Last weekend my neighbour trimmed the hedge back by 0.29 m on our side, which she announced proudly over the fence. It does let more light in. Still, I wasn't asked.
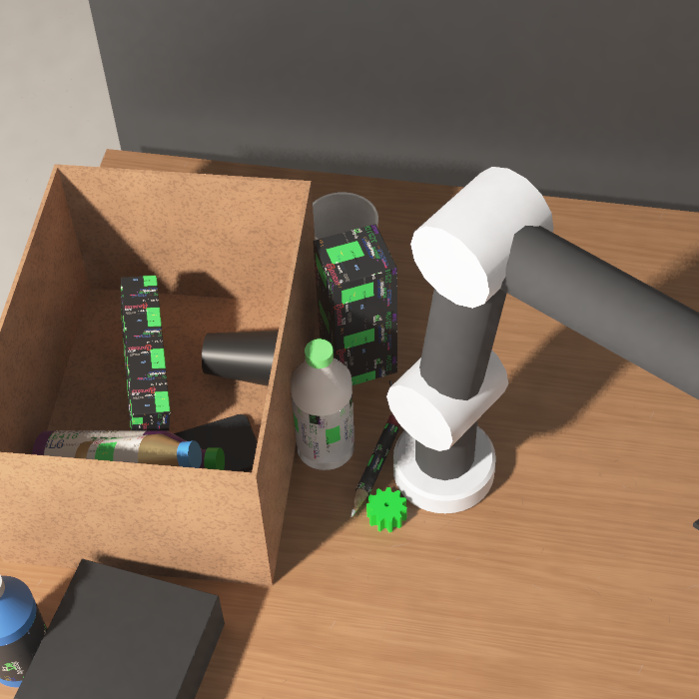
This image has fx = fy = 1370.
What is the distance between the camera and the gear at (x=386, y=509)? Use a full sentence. The camera is separated from the gear at (x=386, y=509) by 1.52 m.
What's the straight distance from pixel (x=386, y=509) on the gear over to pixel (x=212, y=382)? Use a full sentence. A string stretched from pixel (x=386, y=509) on the gear to pixel (x=212, y=382) would measure 0.28 m.
